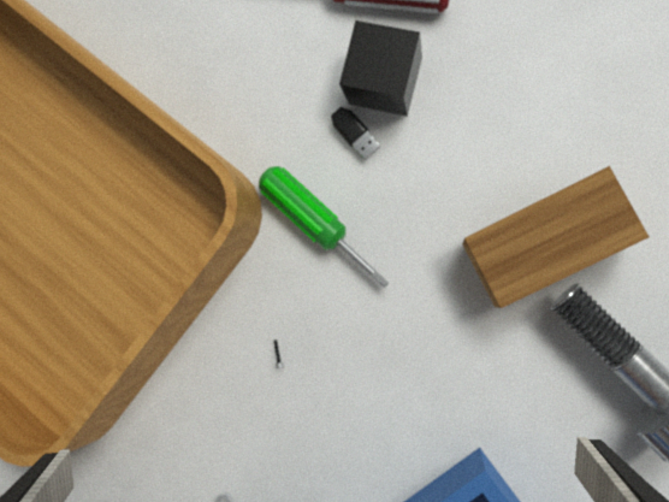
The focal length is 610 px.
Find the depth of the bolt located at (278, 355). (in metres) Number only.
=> 0.362
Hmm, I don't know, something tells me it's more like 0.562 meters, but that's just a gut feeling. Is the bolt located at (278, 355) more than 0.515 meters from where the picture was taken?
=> no
